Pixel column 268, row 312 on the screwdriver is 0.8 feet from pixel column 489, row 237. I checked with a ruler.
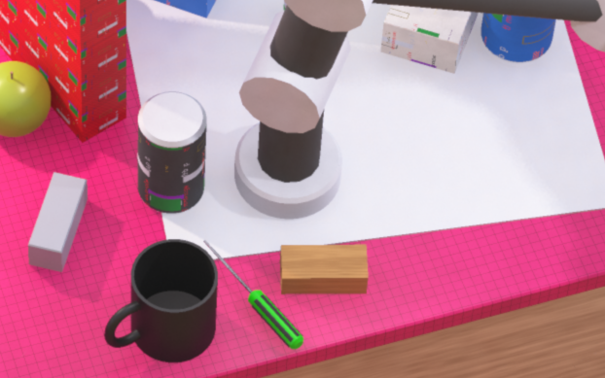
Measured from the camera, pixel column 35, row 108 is 10.4 feet away.
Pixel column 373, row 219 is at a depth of 10.4 feet.
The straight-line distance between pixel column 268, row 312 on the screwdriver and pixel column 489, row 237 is 0.8 feet.
